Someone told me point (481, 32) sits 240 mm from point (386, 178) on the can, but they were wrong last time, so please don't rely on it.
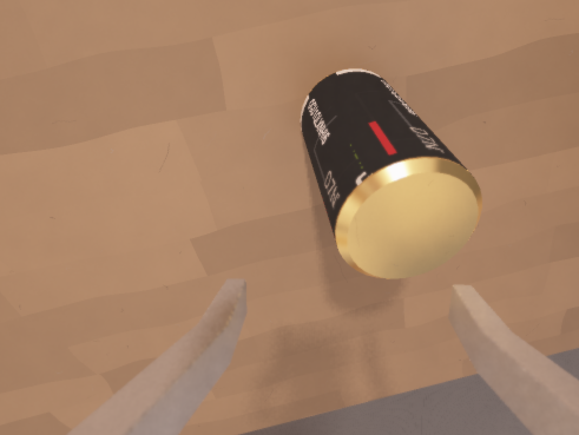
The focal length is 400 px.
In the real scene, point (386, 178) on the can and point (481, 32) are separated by 158 mm, point to point.
